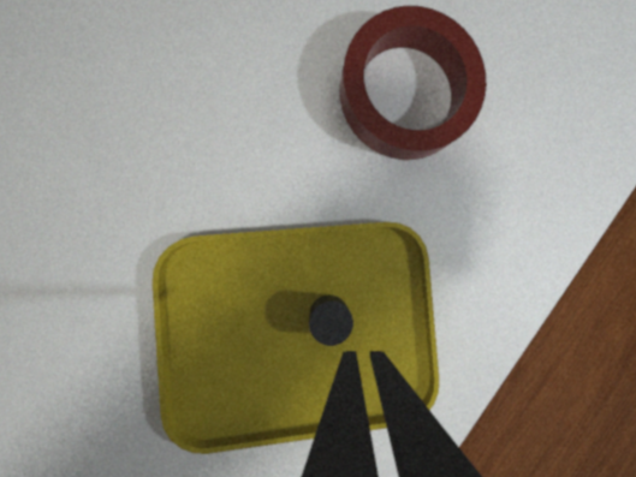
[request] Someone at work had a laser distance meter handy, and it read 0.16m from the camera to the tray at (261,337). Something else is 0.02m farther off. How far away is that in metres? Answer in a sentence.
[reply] That would be 0.18m.
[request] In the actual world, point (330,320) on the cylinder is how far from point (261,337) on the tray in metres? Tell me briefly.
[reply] Straight line: 0.042m.
